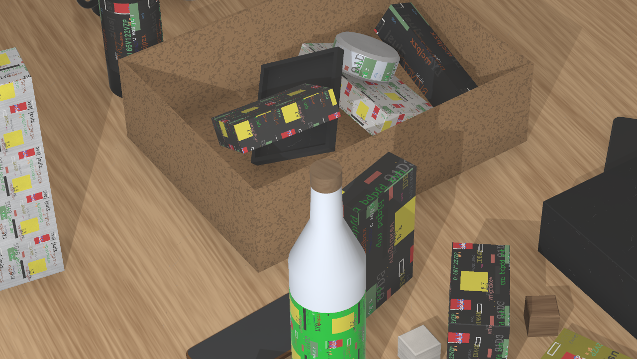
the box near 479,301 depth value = 1.6 metres.
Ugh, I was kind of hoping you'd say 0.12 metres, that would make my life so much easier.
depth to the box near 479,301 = 1.6 metres.
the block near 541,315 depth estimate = 1.64 metres.
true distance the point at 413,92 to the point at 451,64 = 0.06 metres.
